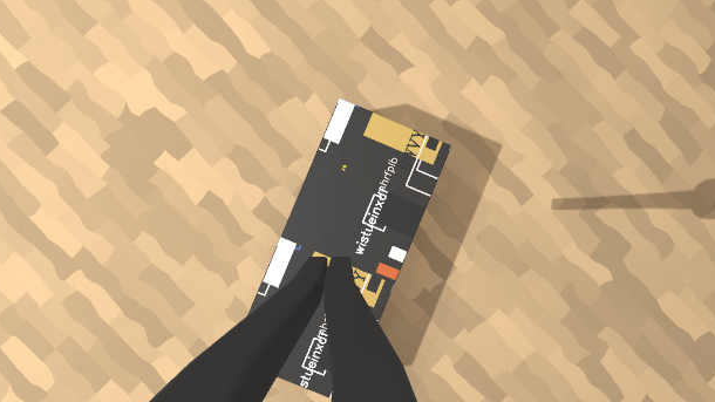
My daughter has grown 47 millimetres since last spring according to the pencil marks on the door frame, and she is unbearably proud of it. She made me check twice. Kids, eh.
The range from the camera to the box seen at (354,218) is 267 millimetres.
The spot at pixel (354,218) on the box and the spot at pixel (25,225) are 304 millimetres apart.
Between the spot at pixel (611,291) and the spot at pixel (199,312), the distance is 388 millimetres.
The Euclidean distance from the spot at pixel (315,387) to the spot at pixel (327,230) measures 121 millimetres.
